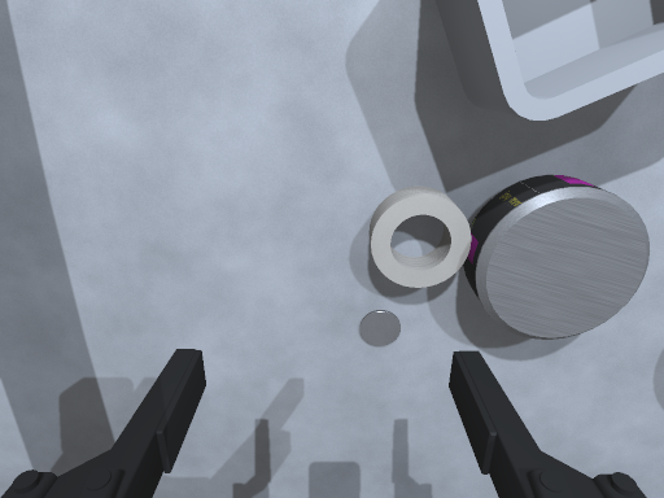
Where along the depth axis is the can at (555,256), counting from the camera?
205 millimeters

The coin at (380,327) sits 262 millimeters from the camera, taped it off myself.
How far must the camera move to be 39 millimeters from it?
223 millimeters

